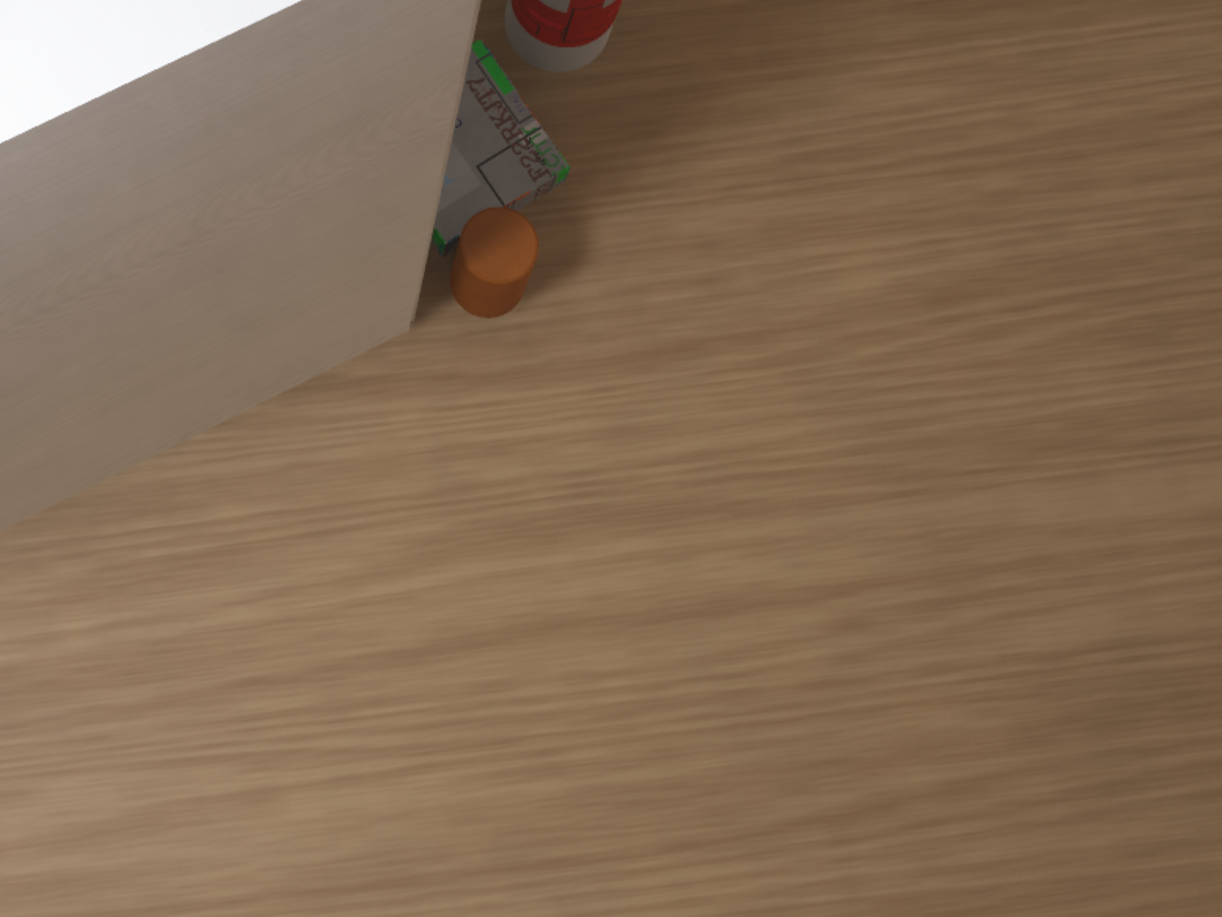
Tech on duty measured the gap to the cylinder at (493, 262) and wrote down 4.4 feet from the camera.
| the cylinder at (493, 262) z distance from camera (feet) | 4.4 |
